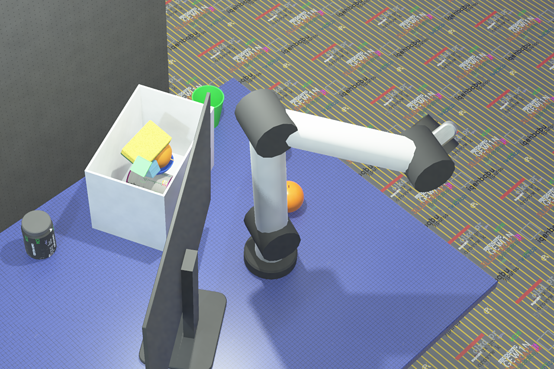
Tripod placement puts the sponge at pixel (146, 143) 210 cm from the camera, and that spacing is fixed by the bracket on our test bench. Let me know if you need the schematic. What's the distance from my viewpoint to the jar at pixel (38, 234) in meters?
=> 2.04m.
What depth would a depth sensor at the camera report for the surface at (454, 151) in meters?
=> 3.21m.
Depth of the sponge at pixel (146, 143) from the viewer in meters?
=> 2.1m.
